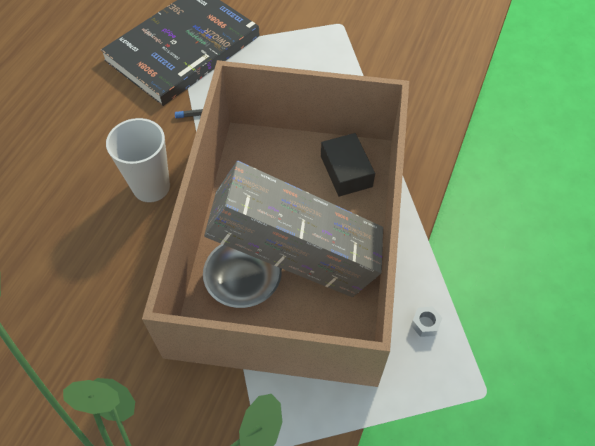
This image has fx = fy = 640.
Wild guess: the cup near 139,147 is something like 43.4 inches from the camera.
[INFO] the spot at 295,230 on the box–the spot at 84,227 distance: 12.7 inches.
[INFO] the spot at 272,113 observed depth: 36.8 inches.
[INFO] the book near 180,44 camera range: 40.4 inches.
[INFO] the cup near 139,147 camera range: 34.5 inches.
